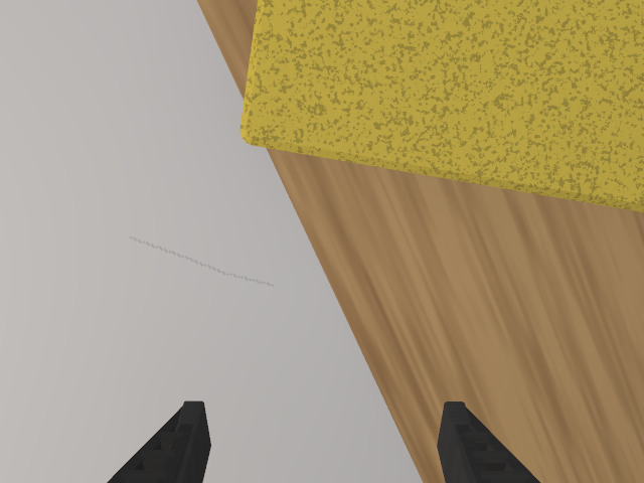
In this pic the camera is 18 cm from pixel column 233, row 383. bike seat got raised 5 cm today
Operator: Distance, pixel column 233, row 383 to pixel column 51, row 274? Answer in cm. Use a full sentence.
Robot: The vector from pixel column 233, row 383 to pixel column 51, row 274 has a length of 7 cm.
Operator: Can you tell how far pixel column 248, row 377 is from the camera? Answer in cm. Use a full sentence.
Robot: Pixel column 248, row 377 has a depth from the camera of 18 cm.
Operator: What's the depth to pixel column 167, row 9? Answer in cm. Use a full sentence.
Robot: Seen from the camera, pixel column 167, row 9 lies at a depth of 16 cm.
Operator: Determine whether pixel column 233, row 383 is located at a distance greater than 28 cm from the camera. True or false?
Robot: False
